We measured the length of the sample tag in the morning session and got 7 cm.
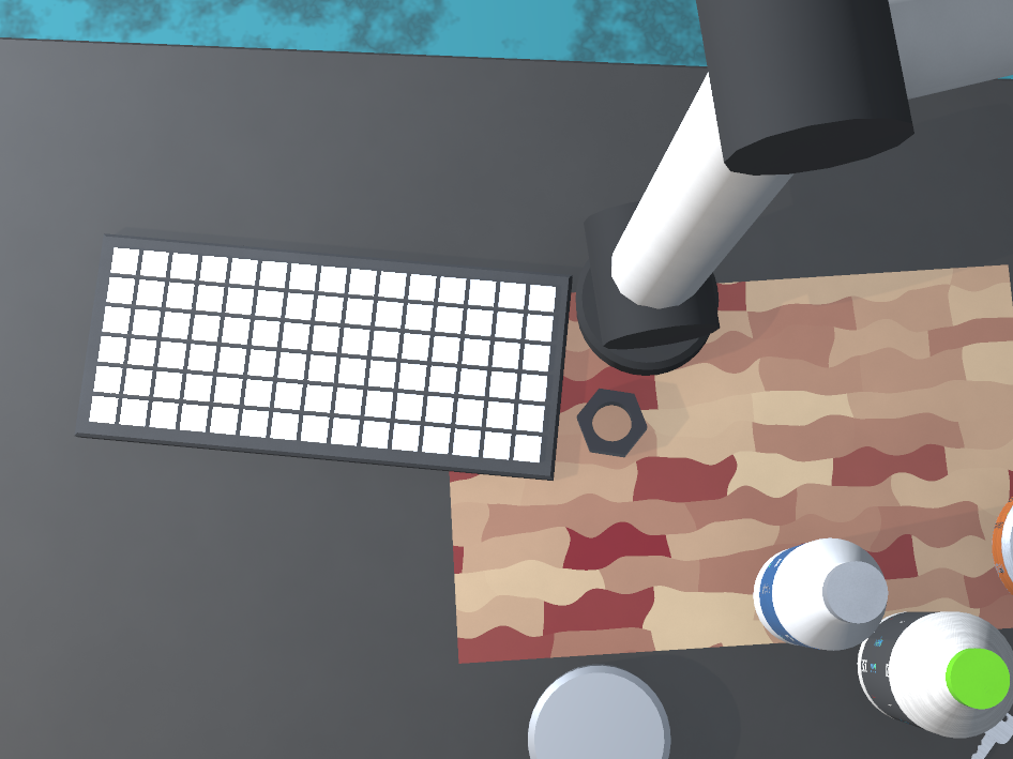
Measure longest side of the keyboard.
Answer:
30 cm
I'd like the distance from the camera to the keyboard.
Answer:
109.6 cm
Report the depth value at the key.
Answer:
106.2 cm
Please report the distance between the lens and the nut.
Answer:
108.5 cm
